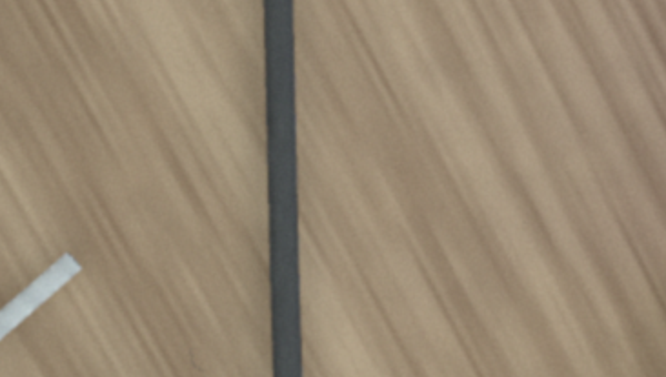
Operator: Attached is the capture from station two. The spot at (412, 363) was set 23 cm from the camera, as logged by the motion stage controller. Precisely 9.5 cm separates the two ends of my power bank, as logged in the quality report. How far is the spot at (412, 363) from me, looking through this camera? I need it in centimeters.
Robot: 23 cm.
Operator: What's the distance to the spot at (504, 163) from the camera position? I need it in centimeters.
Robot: Approximately 23.2 cm.
